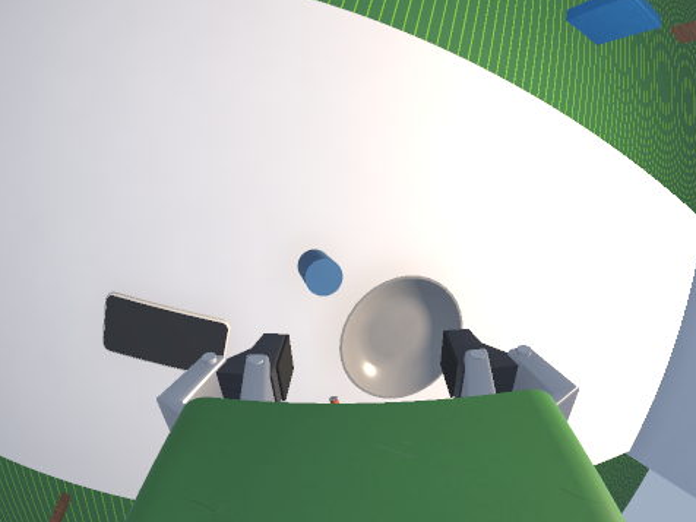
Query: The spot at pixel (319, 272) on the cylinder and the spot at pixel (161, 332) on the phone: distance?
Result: Approx. 18.6cm.
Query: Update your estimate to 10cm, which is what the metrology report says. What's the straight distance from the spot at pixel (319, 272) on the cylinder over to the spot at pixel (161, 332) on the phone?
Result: 10cm.
